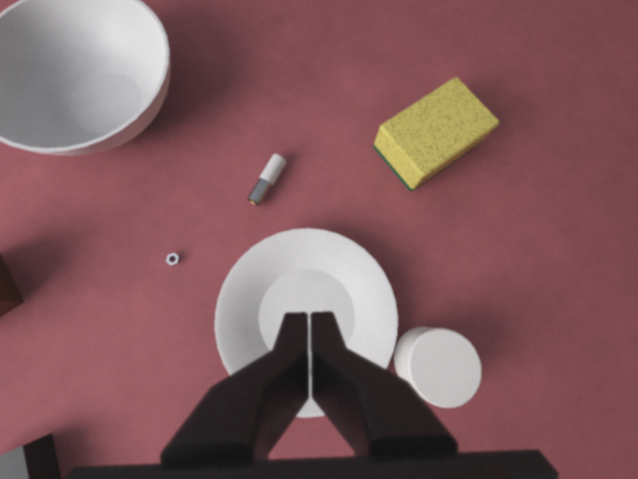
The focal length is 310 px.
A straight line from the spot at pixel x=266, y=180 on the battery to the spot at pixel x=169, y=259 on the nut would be 0.113m long.
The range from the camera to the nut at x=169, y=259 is 0.28m.
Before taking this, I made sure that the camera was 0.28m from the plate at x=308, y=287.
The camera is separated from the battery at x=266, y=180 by 0.293m.
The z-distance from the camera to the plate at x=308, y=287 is 0.28m.
